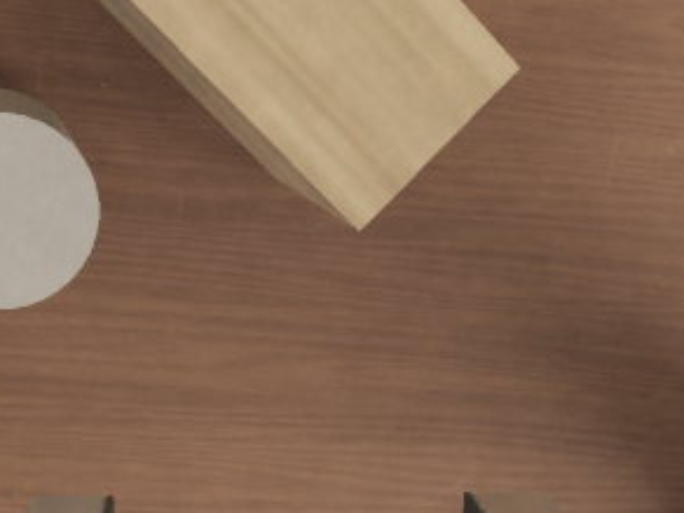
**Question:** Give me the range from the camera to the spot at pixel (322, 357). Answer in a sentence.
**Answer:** The depth is 38.3 cm.

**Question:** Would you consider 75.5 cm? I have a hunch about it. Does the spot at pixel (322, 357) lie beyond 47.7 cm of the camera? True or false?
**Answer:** false

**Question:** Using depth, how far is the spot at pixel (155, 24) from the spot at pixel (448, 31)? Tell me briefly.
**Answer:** Somewhere around 6.7 cm.

